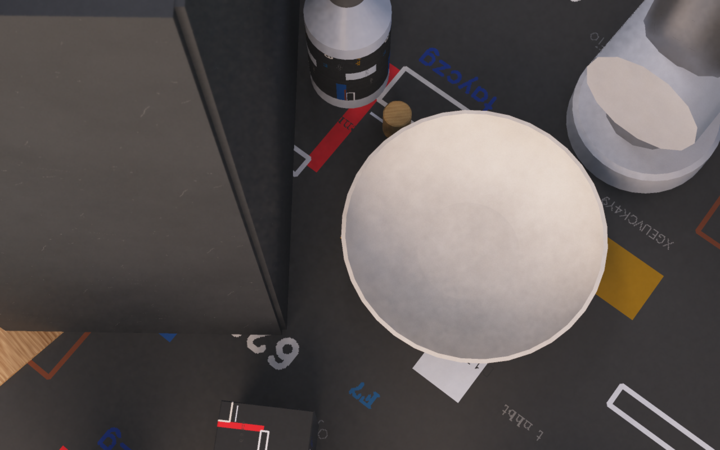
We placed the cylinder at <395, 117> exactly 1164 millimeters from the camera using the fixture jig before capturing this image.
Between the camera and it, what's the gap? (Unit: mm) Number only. 1164
